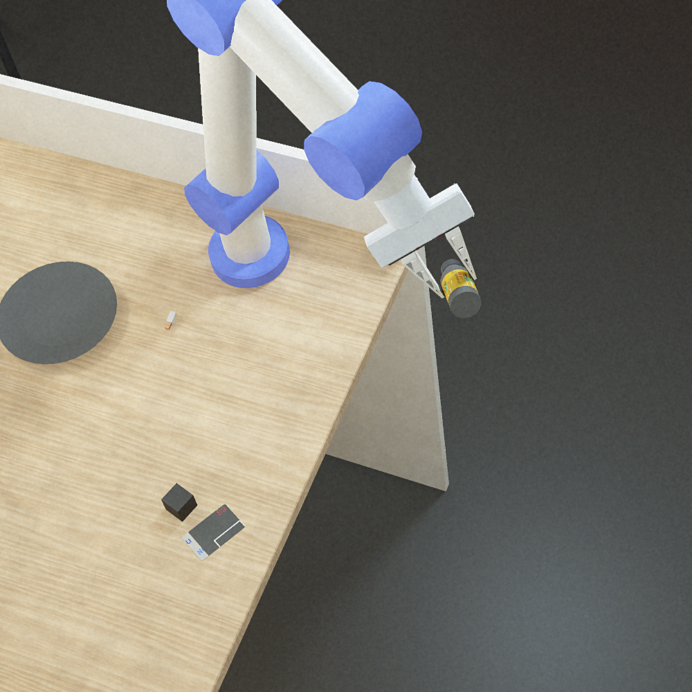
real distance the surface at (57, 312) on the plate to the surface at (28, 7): 2.05 m
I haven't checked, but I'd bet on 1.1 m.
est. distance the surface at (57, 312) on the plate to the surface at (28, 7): 2.05 m
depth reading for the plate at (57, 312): 2.52 m
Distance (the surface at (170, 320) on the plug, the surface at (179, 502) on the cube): 0.36 m
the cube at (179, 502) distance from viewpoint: 2.27 m
